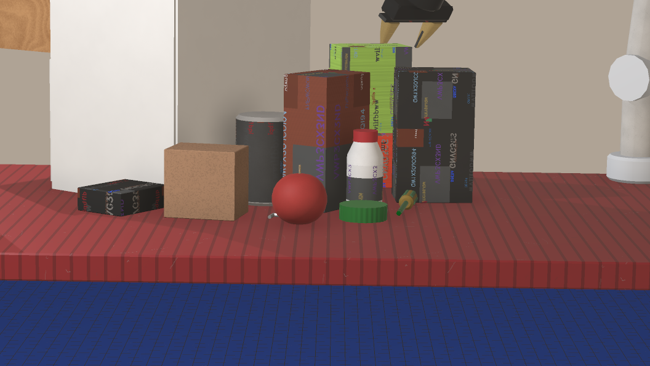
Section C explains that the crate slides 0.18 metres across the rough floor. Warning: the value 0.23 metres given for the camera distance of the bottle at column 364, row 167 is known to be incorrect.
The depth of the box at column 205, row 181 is 2 metres.
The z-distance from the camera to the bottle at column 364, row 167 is 2.05 metres.
